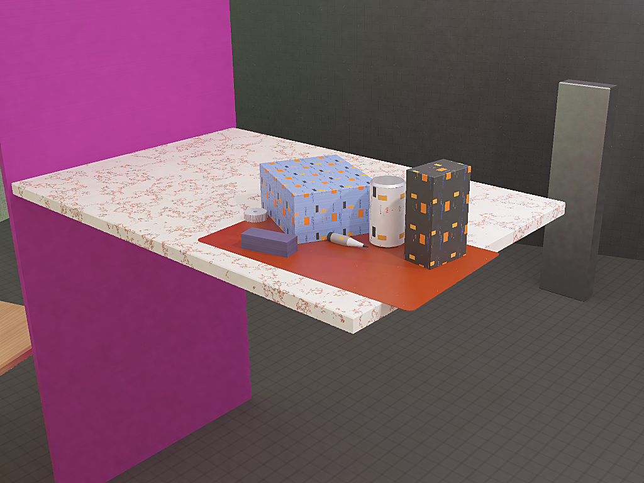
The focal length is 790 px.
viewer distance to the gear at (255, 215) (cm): 158
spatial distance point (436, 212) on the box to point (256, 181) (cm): 63
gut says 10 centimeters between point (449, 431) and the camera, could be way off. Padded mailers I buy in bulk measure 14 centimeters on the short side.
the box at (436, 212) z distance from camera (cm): 133
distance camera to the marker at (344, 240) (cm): 146
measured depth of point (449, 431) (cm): 250
